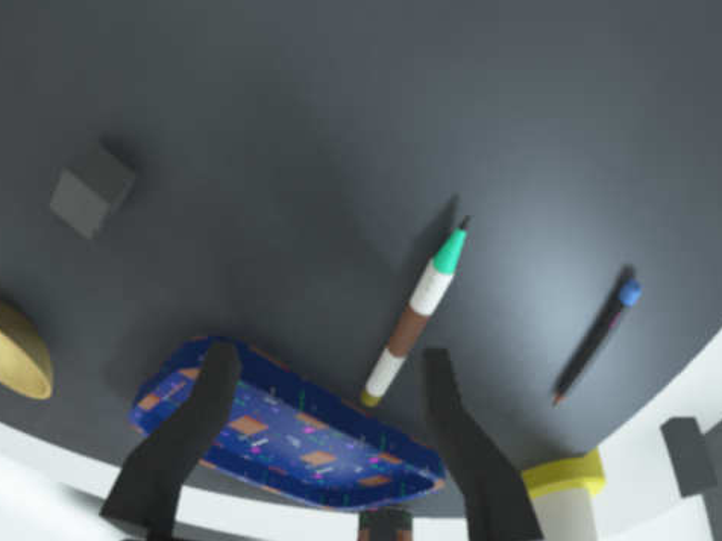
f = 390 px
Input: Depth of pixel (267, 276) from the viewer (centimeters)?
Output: 14.1 cm.
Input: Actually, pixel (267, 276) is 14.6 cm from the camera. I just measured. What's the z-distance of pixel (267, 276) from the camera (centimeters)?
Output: 14.6 cm.
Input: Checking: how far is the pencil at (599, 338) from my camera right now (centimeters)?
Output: 15.2 cm.
